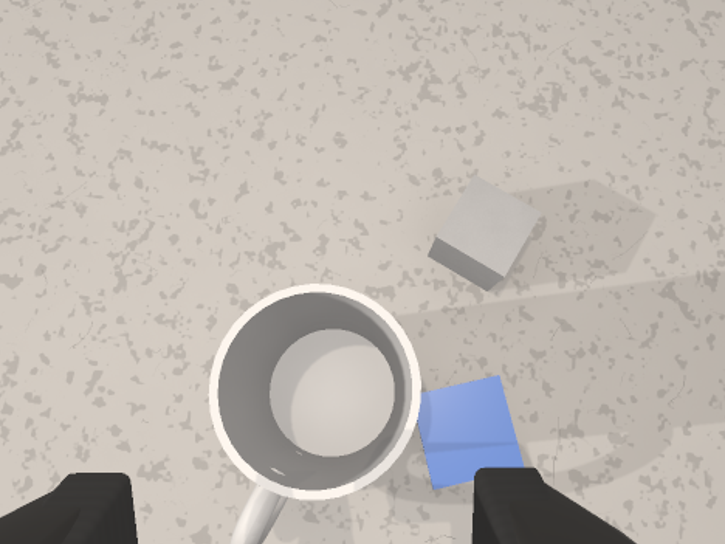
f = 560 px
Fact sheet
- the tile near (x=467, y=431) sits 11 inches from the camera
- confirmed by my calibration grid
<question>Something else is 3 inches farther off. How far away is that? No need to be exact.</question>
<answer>14 inches</answer>
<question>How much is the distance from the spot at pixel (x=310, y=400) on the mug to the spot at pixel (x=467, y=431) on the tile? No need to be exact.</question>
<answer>about 3 inches</answer>
